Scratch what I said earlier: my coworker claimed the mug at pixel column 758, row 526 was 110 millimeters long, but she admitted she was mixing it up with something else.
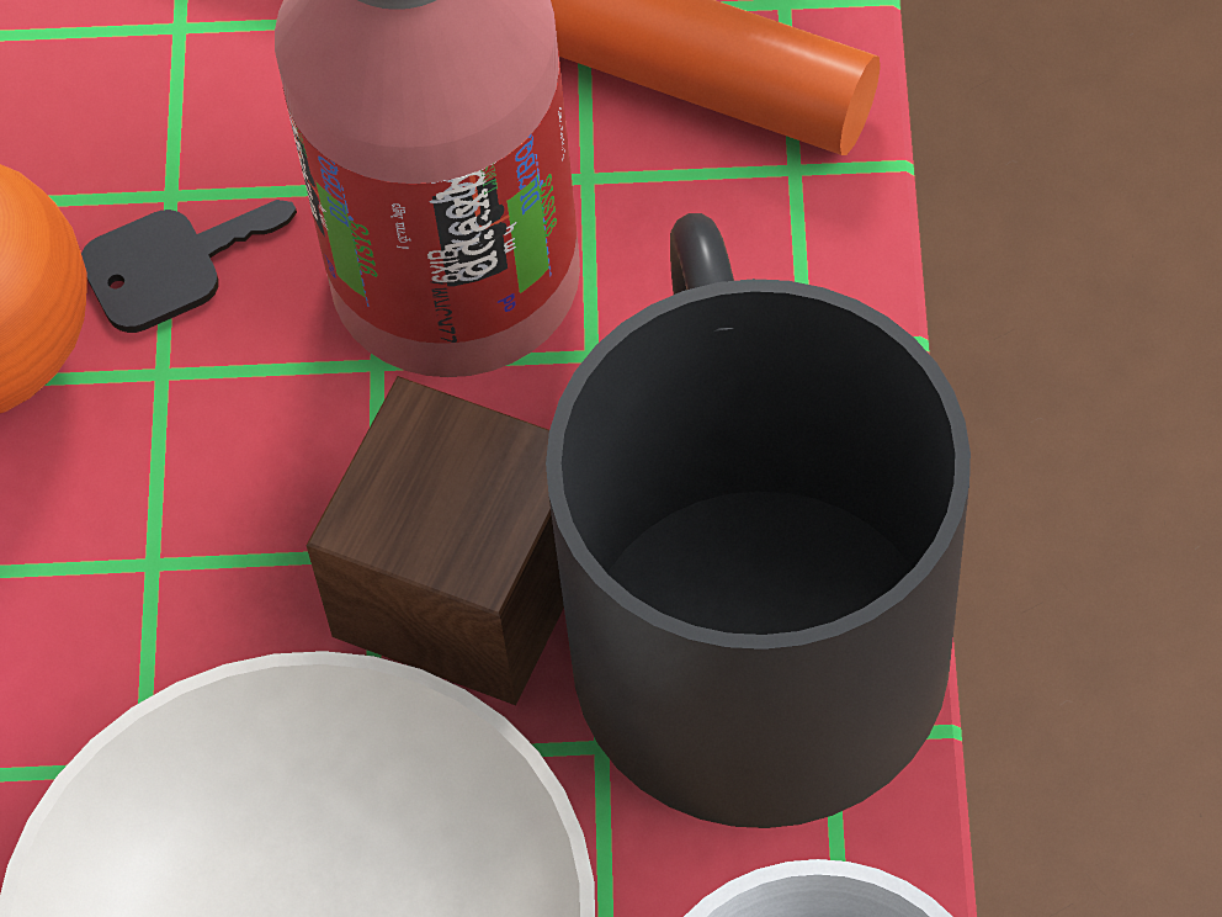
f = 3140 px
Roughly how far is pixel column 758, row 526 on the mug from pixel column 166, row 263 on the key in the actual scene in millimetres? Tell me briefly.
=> The distance is about 155 millimeters.
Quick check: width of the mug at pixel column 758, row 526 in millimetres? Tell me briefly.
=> About 80 millimeters.
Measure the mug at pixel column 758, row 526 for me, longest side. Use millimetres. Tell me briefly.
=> Looks like 117 millimeters.
